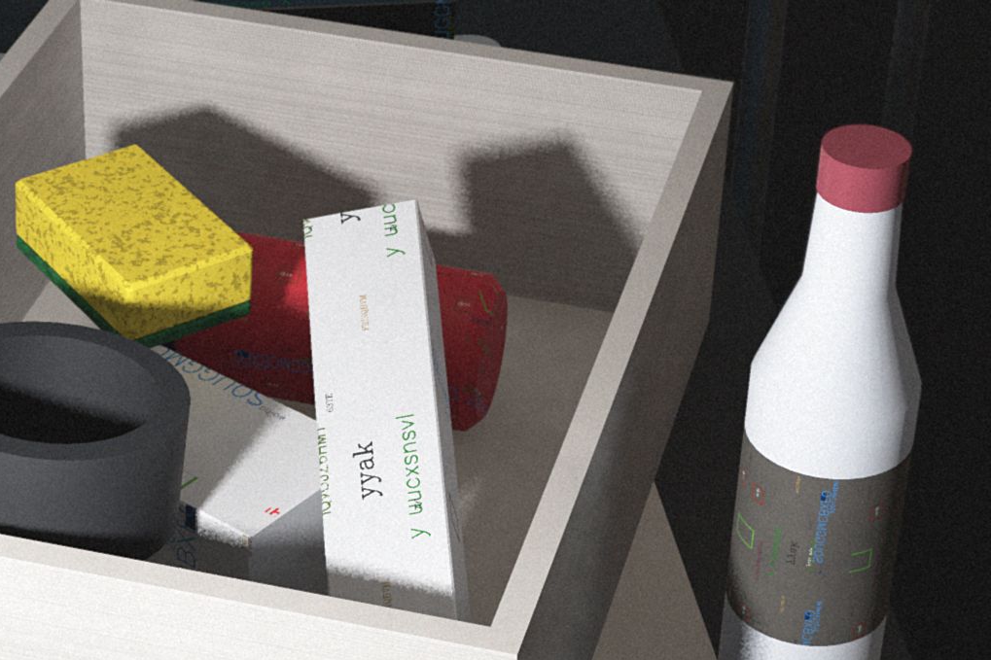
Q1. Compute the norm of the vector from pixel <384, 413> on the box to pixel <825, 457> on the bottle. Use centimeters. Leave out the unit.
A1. 15.8

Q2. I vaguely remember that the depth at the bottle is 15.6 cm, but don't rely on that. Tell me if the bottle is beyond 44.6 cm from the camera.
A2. yes

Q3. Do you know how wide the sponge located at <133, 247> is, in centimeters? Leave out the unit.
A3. 6.6

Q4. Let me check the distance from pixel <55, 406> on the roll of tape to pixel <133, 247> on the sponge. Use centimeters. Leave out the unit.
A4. 9.6

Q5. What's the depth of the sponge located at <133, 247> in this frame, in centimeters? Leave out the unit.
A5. 118

